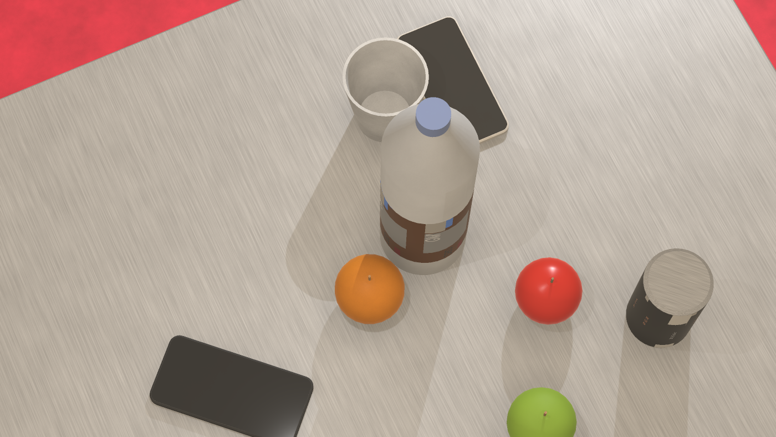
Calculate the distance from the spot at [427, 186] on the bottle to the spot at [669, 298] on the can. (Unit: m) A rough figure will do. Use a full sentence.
Measured point to point, the spot at [427, 186] on the bottle and the spot at [669, 298] on the can are 0.3 m apart.
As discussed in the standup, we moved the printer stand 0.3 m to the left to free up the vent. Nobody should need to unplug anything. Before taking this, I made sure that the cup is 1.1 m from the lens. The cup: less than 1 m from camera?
no
